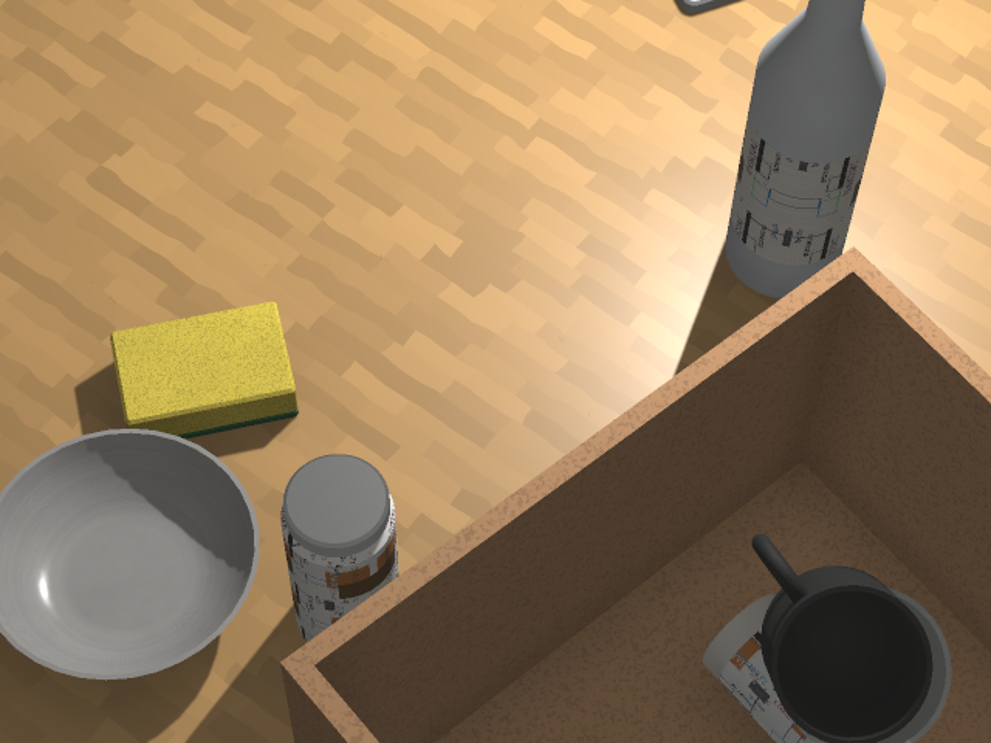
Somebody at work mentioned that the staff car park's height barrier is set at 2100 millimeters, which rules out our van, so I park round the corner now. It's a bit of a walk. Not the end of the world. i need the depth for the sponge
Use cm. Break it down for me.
Actual size ≈ 7.2 cm
Endpoints: (193, 318), (215, 432)
Size in the image = √((215 − 193)² + (432 − 318)²) = 116 px
Focal length ≈ 2280 px
Distance = focal length × actual size ÷ size in the image = 2280 × 7.2 ÷ 116 = 141.5 cm
